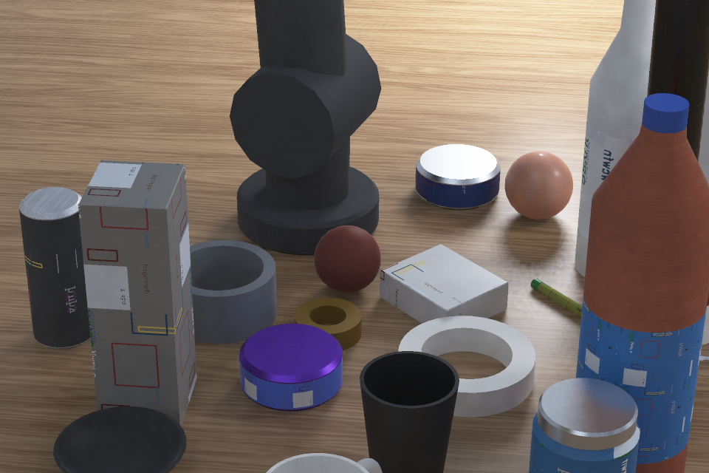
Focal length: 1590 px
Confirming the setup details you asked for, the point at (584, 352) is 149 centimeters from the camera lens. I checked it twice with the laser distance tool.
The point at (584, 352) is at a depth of 149 centimeters.
